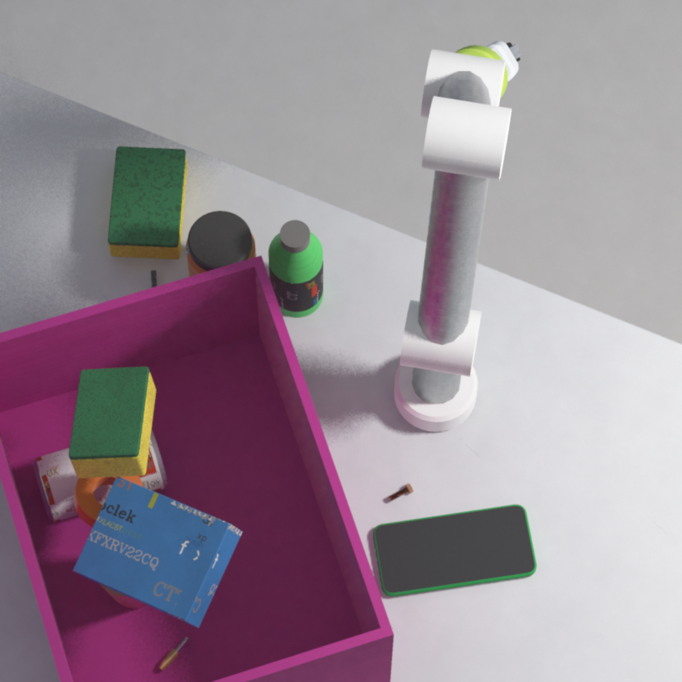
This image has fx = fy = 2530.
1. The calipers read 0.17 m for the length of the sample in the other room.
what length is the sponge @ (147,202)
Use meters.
0.12 m.
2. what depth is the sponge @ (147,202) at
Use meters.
2.62 m.
